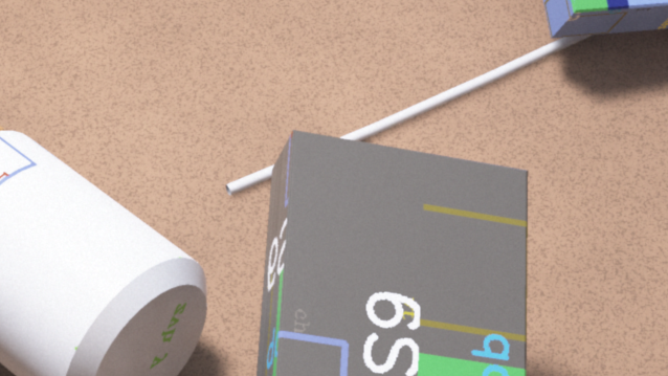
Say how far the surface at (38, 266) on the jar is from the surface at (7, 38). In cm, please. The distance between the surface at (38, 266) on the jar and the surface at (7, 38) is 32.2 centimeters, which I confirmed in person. 32.2 centimetres
